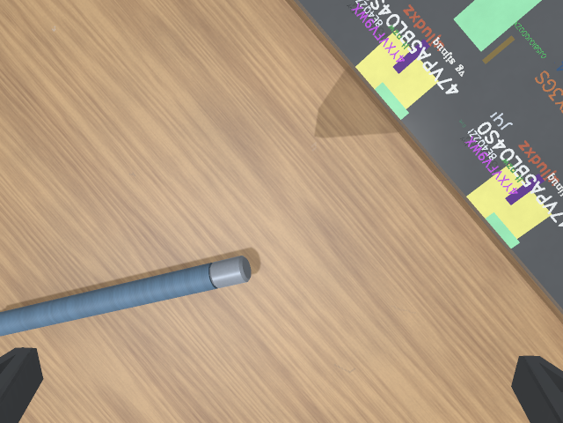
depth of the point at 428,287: 19.4 cm
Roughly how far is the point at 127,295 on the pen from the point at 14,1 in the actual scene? 12 cm
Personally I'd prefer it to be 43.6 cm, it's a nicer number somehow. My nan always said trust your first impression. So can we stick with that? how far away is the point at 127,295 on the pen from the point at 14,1 12 cm
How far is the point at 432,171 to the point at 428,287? 4.2 cm
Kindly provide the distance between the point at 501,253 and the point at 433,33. 81.2 cm
